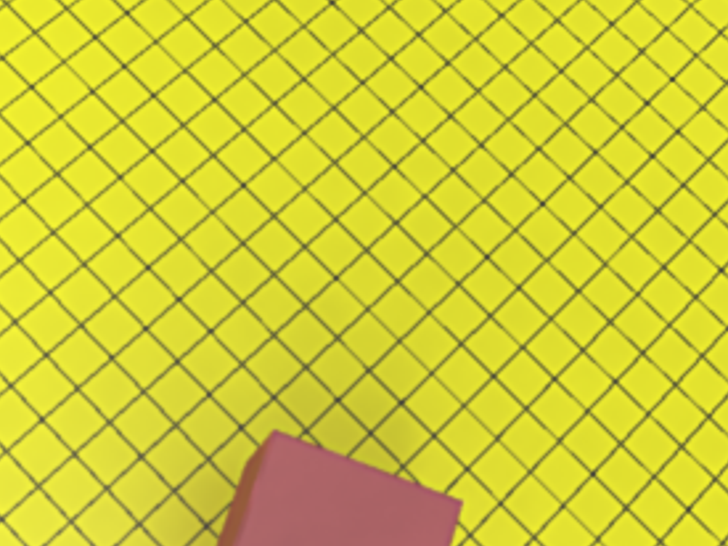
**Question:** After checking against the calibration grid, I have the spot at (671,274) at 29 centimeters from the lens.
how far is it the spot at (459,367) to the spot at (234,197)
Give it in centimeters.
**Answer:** 7 centimeters

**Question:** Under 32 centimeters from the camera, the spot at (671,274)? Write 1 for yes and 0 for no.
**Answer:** 1

